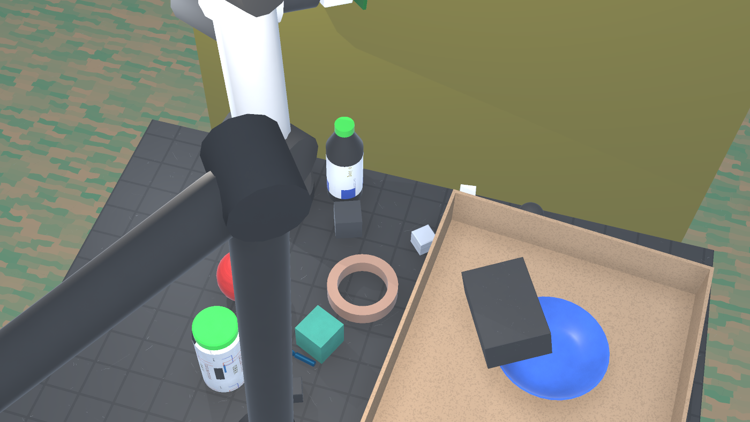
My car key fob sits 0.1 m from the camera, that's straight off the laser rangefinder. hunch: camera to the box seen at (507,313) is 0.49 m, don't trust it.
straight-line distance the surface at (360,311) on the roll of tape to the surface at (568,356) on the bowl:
0.31 m
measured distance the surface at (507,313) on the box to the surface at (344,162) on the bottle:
0.34 m
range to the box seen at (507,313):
1.32 m
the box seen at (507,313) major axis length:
0.15 m
